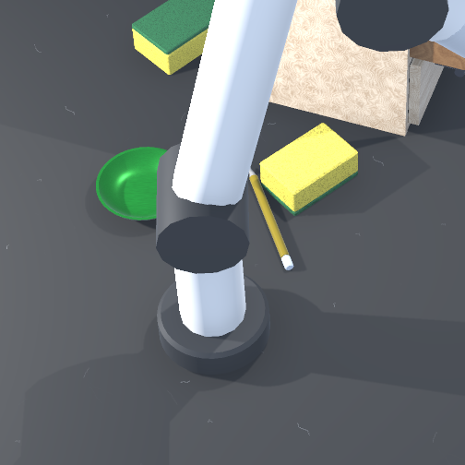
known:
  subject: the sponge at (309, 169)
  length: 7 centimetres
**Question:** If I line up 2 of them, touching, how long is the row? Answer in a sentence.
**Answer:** That comes to 14 centimetres.

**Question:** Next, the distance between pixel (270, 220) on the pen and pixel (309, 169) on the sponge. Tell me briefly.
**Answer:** 5 centimetres

